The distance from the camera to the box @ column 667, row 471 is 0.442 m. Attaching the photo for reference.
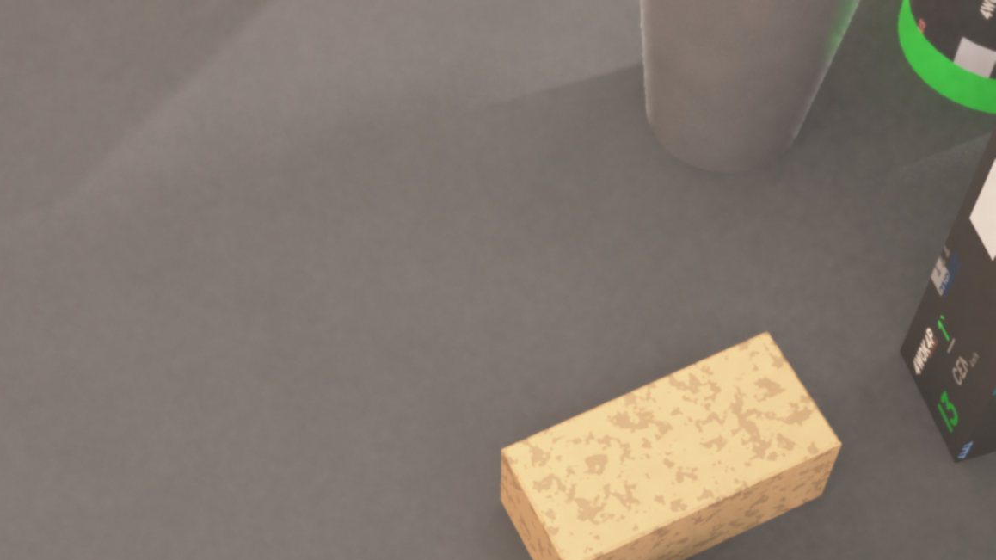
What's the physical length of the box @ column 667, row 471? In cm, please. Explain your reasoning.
Depth: about 44.2 cm (as stated)
Opposite edges: (521, 537), (813, 401)
Size in the image = sqrt((813 - 521)^2 + (537 - 401)^2) = 322 px
Focal length: about 1720 px
Physical size = depth * size in the image / focal length = 44.2 * 322 / 1720 = 8.3 cm
